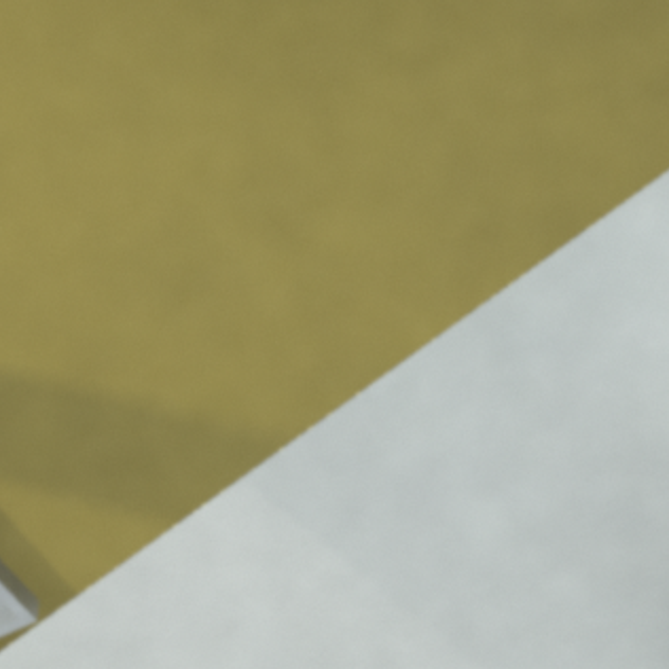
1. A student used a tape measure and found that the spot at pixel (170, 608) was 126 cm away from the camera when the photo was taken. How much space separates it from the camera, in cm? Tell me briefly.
That's 126 cm.
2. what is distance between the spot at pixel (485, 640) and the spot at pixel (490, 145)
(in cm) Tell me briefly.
I get 121 cm.
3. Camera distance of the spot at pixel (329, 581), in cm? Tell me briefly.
It's 128.3 cm away.
